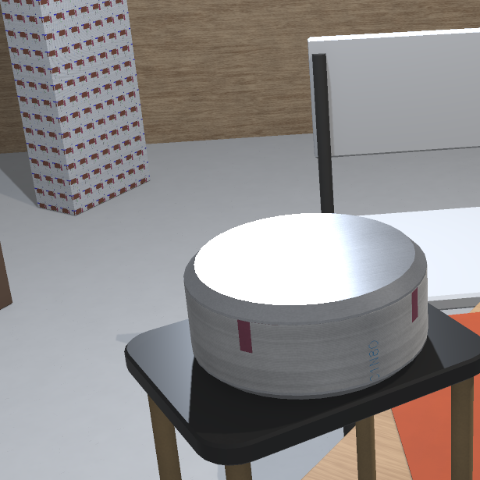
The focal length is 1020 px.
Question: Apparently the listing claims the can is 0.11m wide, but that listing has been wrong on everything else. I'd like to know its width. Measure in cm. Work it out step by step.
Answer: Distance from the camera ≈ 34.4 cm
Opposite edges: (186, 306), (427, 306)
Size in the image = 427 − 186 = 241 px
Real size = distance from the camera × size in the image / focal length = 34.4 × 241 / 1020 = 8.1 cm
